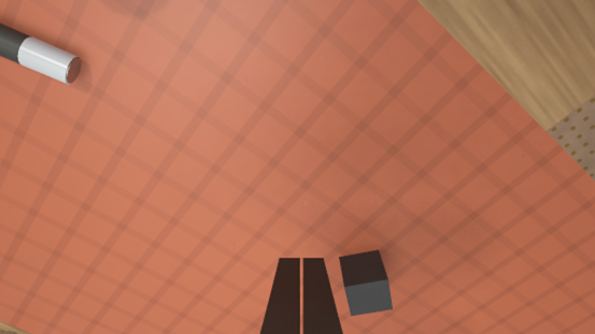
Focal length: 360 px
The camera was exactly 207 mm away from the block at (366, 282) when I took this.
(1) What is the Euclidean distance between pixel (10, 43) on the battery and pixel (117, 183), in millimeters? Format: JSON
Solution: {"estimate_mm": 82}
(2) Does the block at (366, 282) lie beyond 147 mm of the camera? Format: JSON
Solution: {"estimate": true}
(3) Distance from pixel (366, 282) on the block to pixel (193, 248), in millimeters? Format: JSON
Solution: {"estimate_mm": 108}
